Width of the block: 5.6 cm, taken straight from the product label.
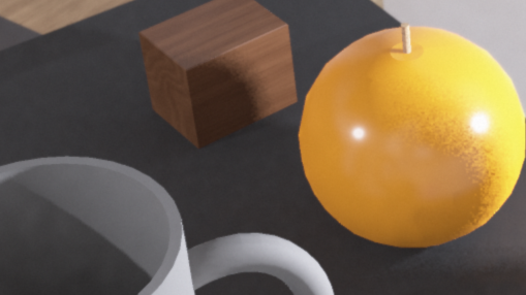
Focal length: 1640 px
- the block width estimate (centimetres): 5.6
